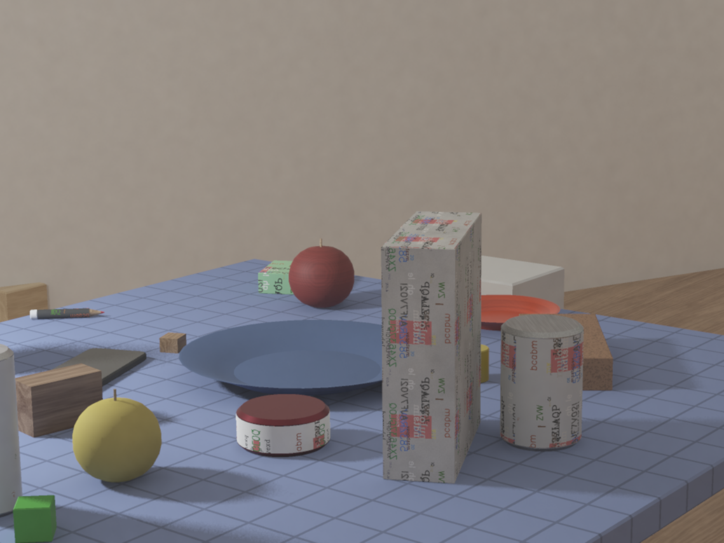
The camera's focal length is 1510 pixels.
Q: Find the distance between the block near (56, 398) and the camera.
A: The z-distance from the camera to the block near (56, 398) is 1.42 metres.
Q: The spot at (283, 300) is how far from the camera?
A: The distance from the camera to the spot at (283, 300) is 1.93 metres.
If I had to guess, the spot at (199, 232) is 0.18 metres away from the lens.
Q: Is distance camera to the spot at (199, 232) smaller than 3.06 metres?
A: no
